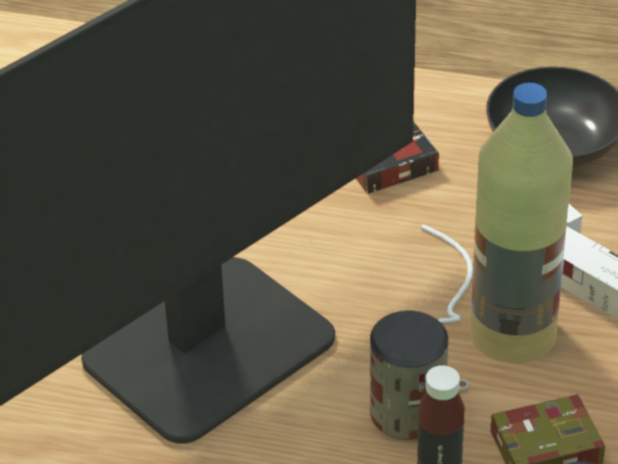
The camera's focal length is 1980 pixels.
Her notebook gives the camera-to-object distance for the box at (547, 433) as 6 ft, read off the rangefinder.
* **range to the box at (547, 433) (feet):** 6
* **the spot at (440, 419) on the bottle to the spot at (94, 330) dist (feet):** 1
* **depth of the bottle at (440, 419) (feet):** 6
